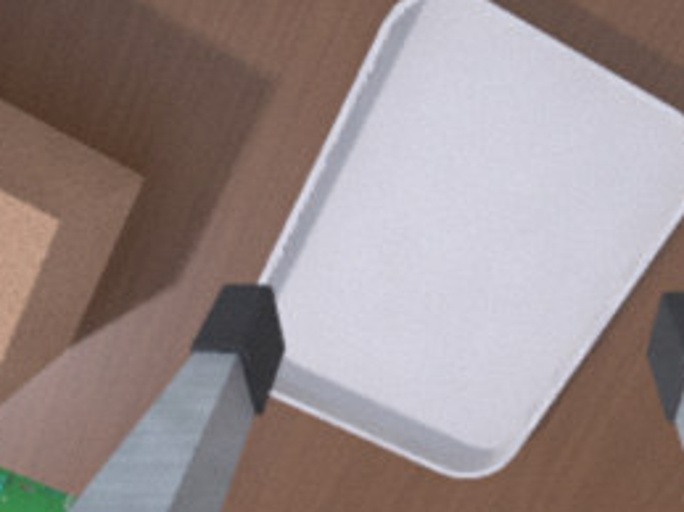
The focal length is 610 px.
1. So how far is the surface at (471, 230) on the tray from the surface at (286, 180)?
10.8 cm
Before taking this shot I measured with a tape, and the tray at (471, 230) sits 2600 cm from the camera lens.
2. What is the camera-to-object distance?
I think there's been a mix-up: it looks like 34 cm, not 2600 cm.
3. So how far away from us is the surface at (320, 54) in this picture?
32.4 cm
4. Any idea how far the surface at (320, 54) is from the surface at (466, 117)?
8.4 cm
